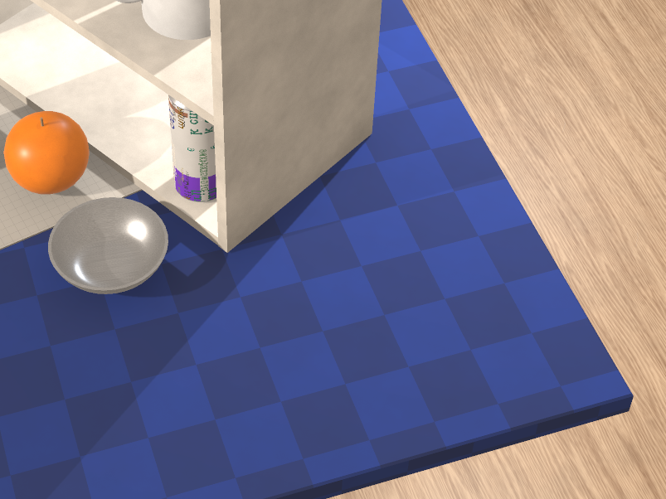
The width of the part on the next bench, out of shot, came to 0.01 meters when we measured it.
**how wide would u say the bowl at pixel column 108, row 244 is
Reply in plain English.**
roughly 0.11 meters

